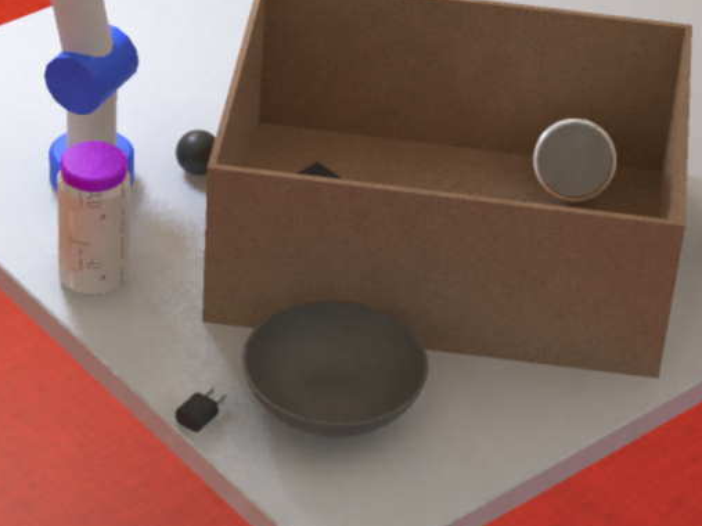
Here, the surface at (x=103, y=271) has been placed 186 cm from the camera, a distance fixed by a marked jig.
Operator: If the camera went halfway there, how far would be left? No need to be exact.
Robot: 93 cm
